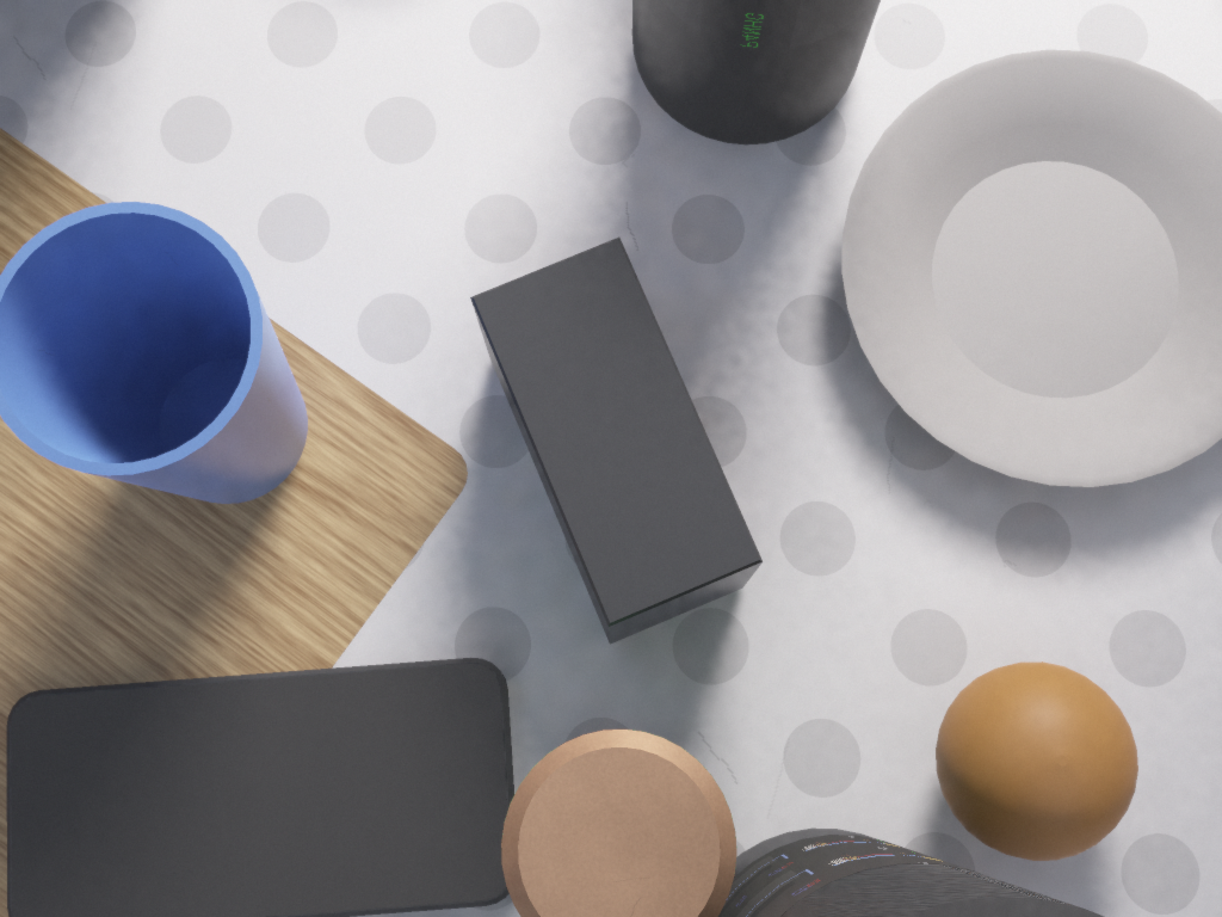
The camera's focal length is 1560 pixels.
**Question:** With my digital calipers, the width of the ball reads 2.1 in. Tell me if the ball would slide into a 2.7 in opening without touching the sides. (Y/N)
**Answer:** Y

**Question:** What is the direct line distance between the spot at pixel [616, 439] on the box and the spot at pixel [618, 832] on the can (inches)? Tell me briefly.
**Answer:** 4.6 in

